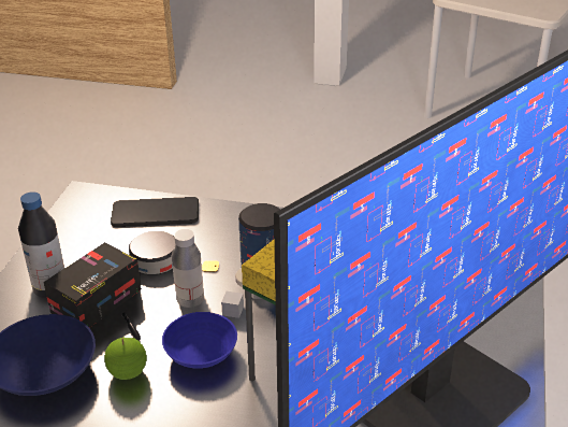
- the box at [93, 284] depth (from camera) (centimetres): 130.3
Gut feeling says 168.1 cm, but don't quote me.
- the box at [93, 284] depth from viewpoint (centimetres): 130.3
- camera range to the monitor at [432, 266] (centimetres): 99.6
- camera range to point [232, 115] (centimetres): 322
